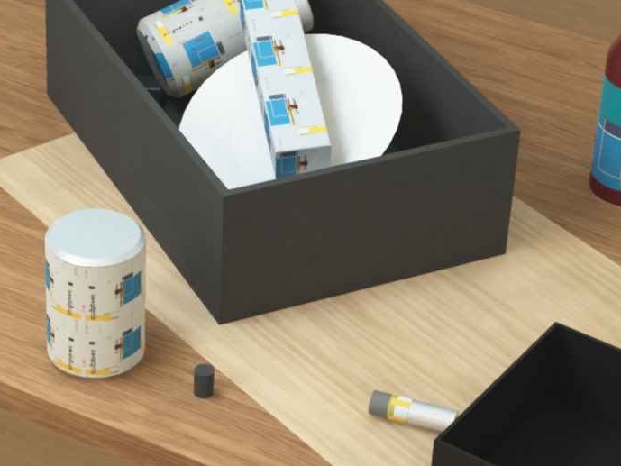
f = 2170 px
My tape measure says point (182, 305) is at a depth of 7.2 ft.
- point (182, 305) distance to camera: 7.2 ft
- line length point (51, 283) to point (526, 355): 1.5 ft
